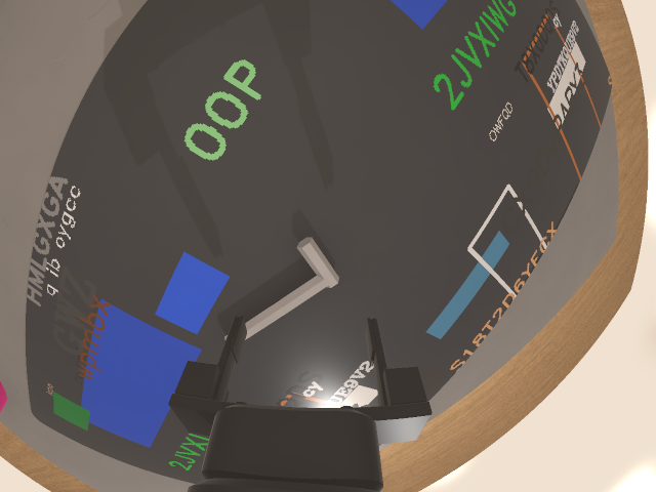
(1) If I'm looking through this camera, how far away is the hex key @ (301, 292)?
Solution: 0.159 m.
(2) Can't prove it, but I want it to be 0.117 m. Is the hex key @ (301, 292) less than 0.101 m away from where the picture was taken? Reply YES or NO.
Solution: NO.
